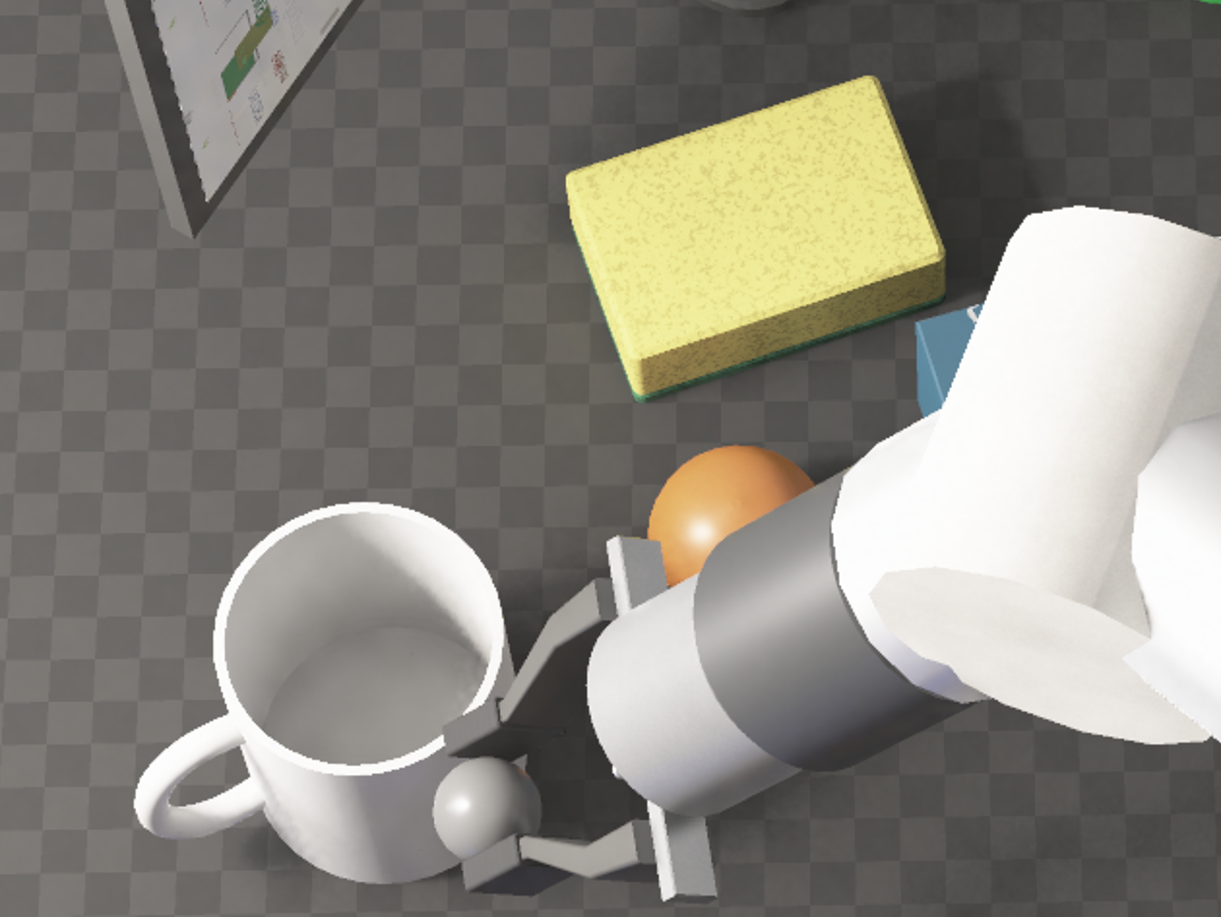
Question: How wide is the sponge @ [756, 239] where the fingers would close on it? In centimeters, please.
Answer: 8 cm

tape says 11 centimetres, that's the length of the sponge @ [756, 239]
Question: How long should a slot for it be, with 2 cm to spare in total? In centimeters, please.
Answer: 13 cm

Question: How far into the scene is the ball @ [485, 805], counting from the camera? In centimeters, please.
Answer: 183 cm

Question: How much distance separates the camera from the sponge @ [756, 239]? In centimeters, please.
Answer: 203 cm

